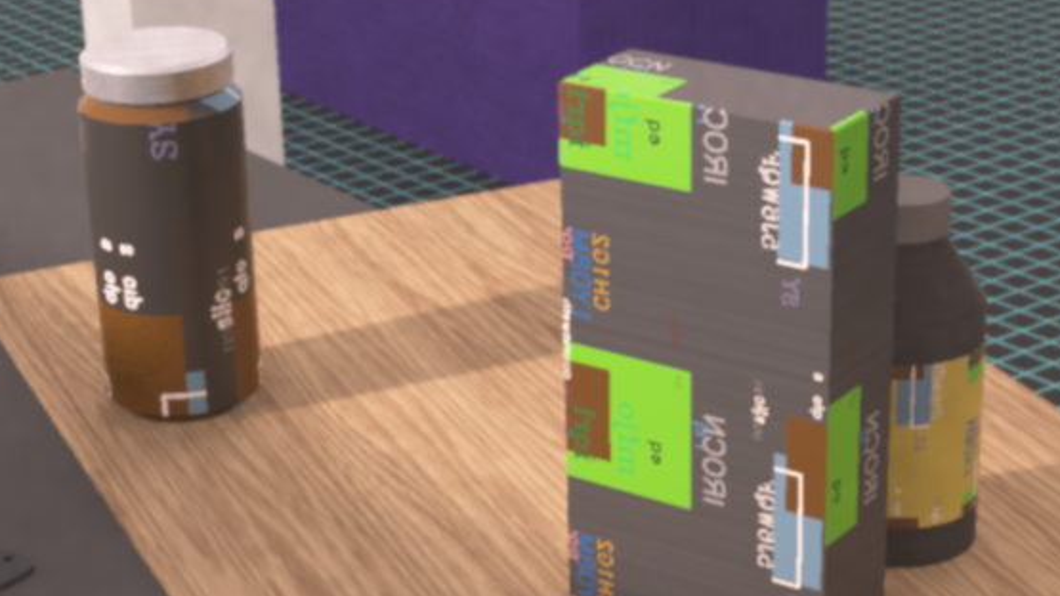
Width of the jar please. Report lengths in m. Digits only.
0.06
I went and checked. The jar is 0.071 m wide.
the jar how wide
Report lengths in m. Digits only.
0.071
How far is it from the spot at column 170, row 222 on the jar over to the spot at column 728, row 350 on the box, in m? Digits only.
0.309
